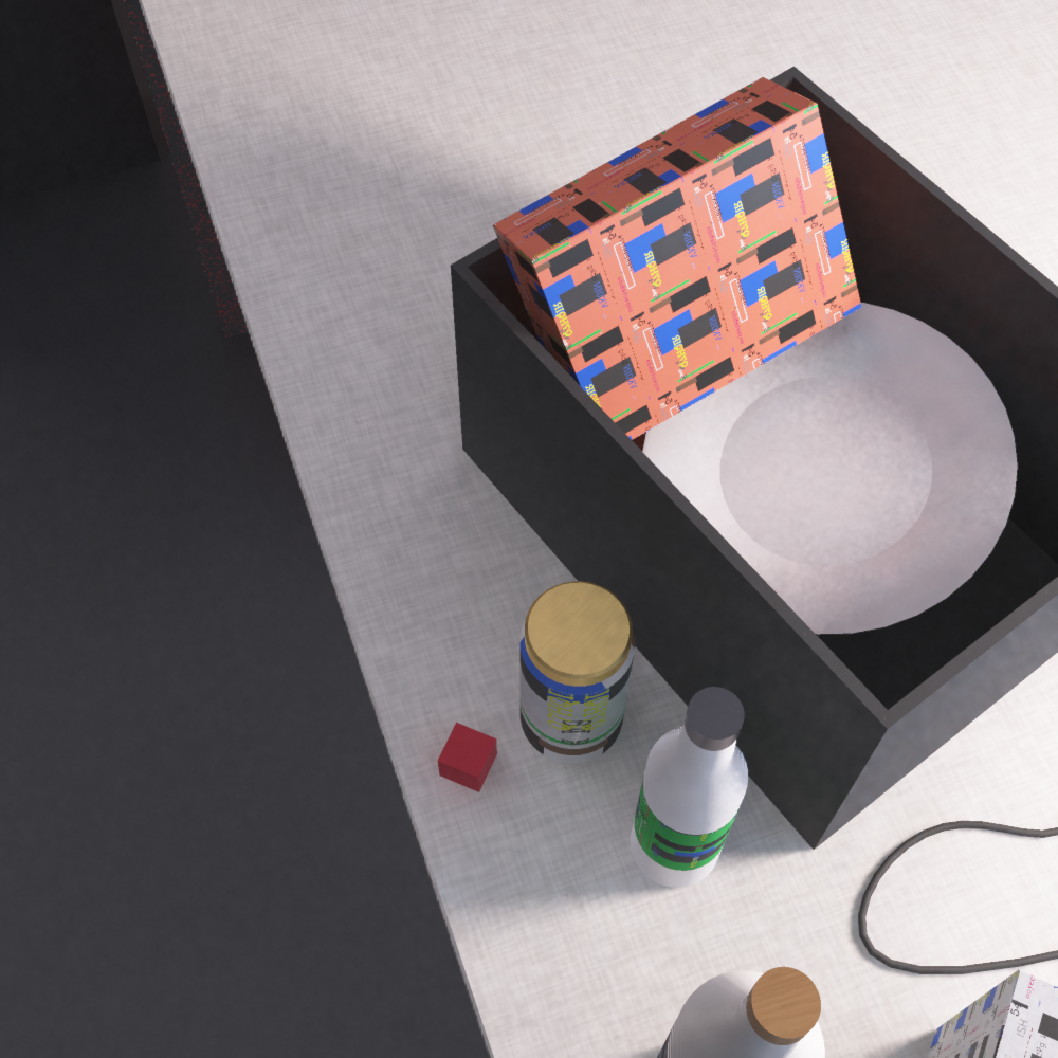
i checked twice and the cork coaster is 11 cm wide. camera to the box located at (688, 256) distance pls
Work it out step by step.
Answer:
Physical size ≈ 21.3 cm
Opposite edges: (541, 343), (834, 182)
Size in the image = √((834 - 541)² + (343 - 182)²) = 334 px
Focal length ≈ 1420 px
Depth = focal length × physical size / size in the image = 1420 × 21.3 / 334 = 90.6 cm
